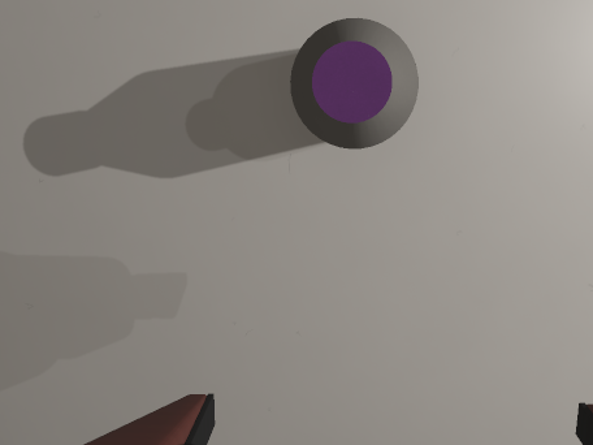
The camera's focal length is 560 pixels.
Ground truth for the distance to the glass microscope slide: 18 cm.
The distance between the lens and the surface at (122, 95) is 37.2 cm.
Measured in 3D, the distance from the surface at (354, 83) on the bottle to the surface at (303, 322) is 22.5 cm.
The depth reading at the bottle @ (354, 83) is 20.4 cm.
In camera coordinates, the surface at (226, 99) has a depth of 36.4 cm.
